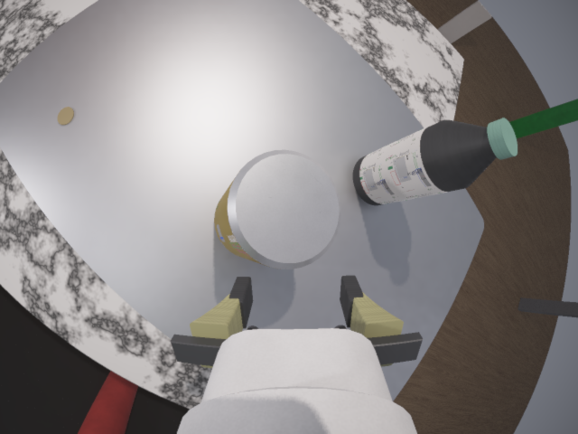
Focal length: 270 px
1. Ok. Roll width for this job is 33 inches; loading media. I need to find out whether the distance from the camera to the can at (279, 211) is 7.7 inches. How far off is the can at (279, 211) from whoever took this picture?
about 6.2 inches
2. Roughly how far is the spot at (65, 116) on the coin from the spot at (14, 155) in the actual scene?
about 2.9 inches
